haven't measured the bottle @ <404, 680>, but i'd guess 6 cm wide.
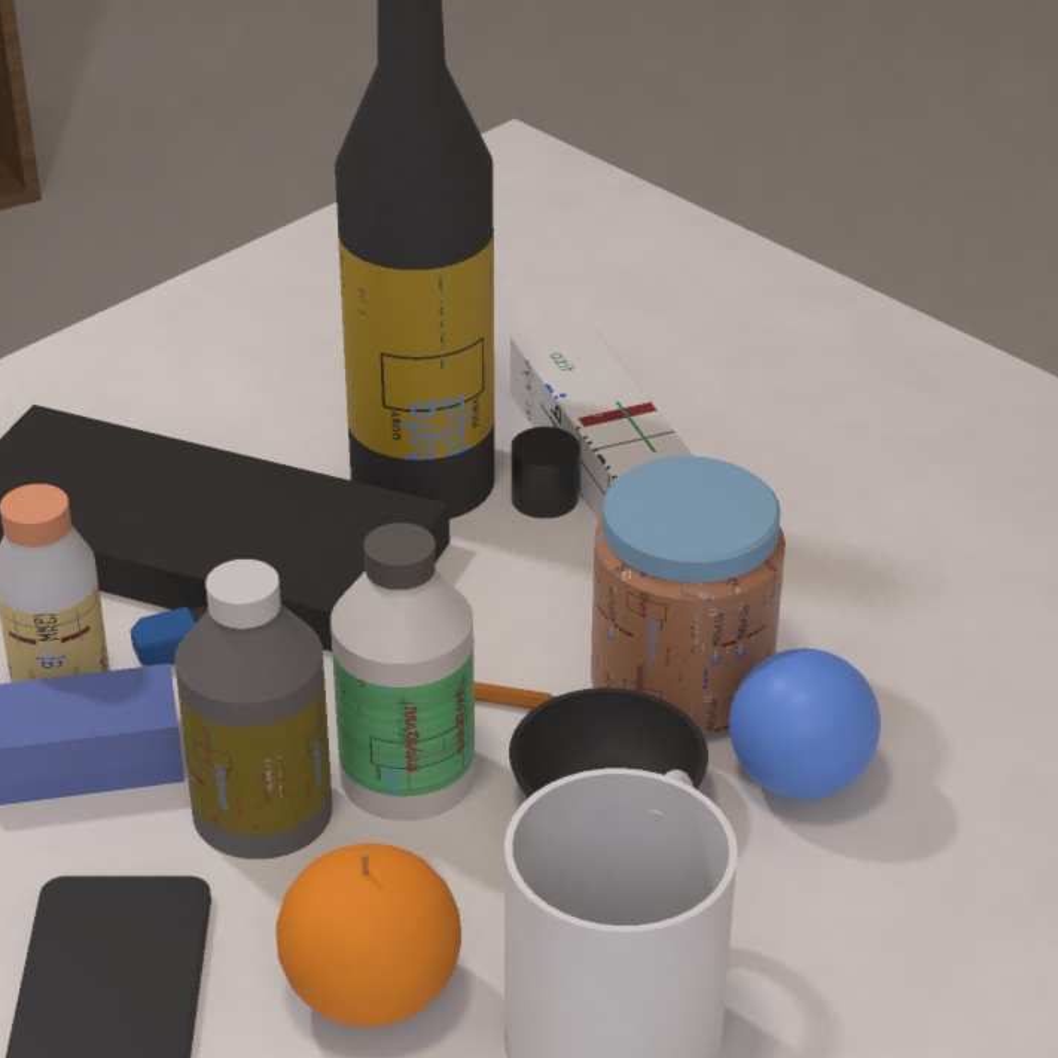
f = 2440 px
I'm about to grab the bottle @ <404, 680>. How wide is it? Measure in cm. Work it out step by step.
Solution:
Depth ≈ 105.2 cm
Opposite edges: (333, 673), (473, 669)
Span in the image = √((473 - 333)² + (673 - 669)²) = 140 px
True span = depth · span in the image / focal length = 105.2 · 140 / 2440 = 6.0 cm
